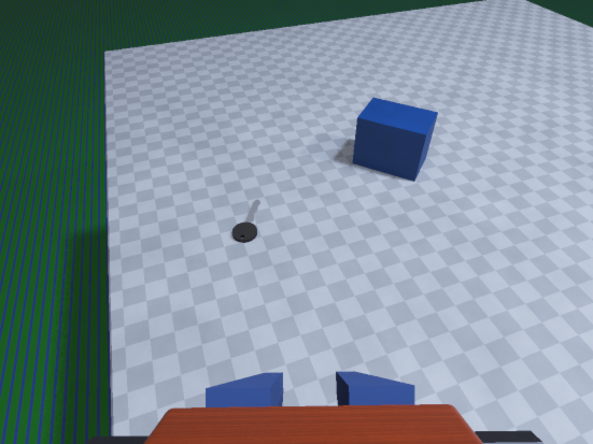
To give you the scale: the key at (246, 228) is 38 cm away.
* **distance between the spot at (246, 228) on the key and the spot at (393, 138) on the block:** 17.7 cm
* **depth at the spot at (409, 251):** 36.2 cm
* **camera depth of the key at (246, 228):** 38 cm
